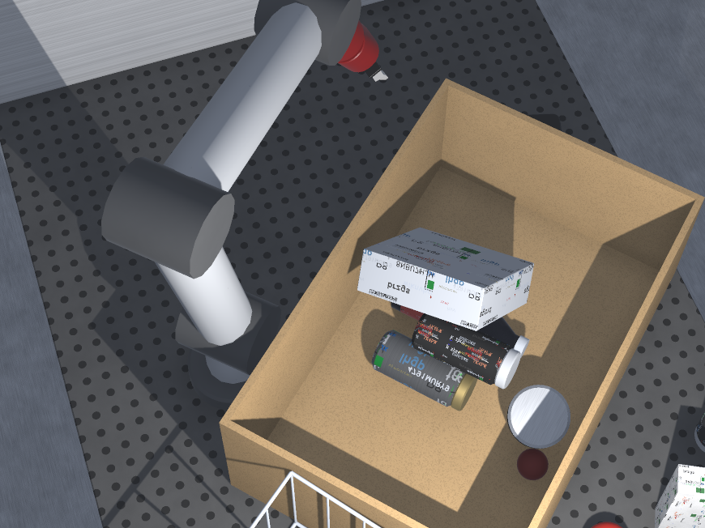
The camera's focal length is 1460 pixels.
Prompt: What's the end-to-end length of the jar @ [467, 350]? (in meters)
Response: I'd say 0.15 m.

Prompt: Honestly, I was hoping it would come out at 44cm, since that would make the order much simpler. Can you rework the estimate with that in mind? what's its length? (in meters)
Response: I'd put the jar @ [467, 350] at 0.15 m.

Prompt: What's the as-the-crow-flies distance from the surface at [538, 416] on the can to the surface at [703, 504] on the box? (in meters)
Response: approx 0.25 m

